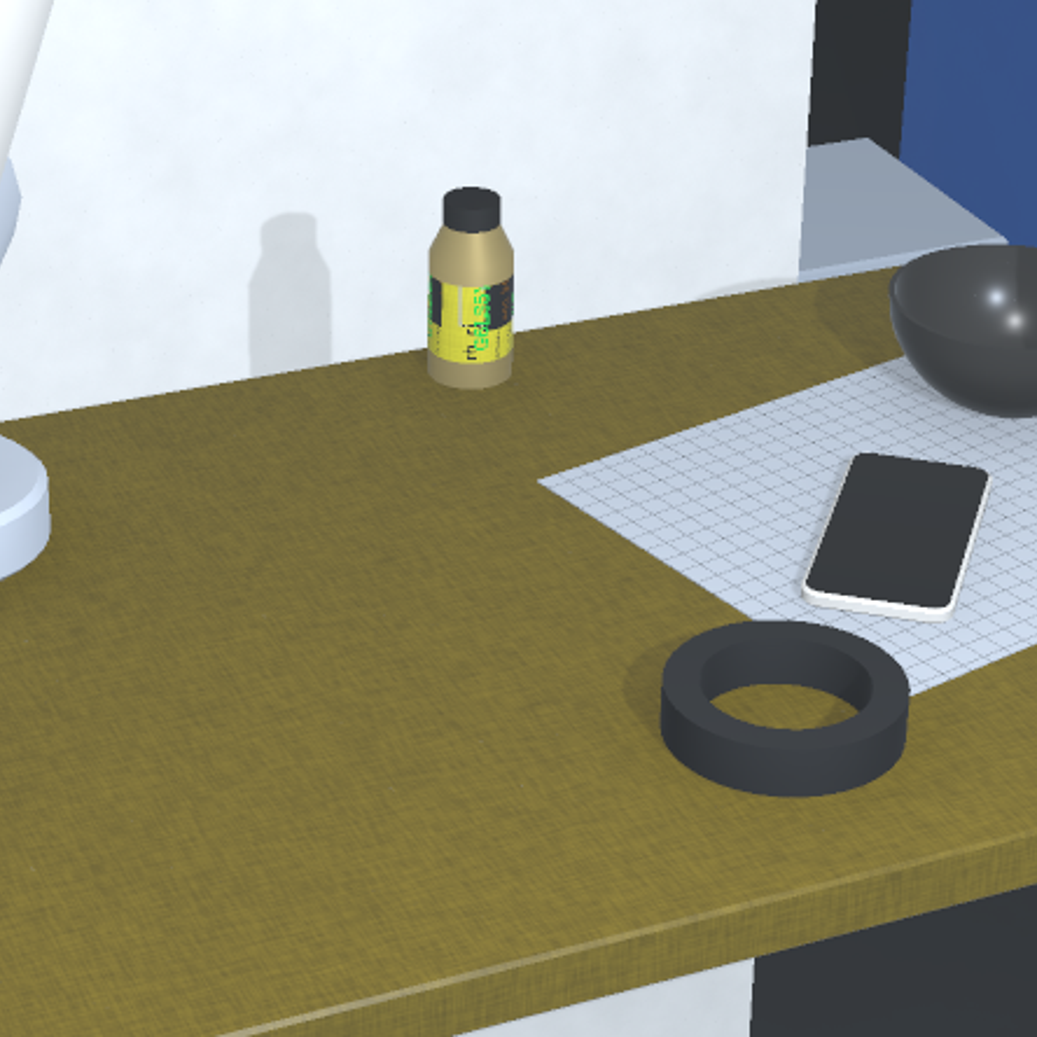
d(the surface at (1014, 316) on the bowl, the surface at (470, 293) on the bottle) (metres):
0.3
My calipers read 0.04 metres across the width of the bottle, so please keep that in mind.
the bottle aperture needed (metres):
0.04
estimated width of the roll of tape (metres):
0.1
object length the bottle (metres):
0.1
